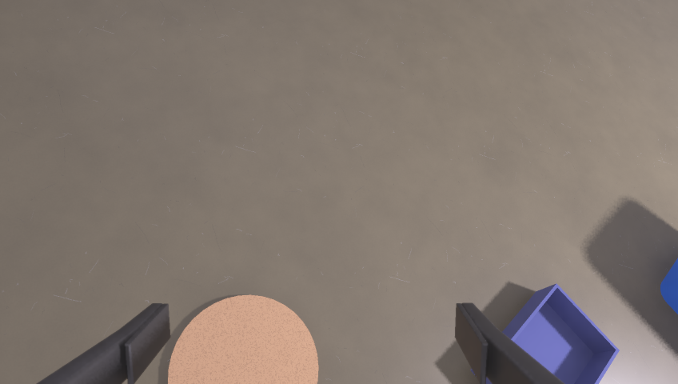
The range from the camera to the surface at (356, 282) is 321 millimeters.
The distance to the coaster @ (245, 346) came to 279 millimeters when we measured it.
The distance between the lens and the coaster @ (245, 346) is 279 millimeters.
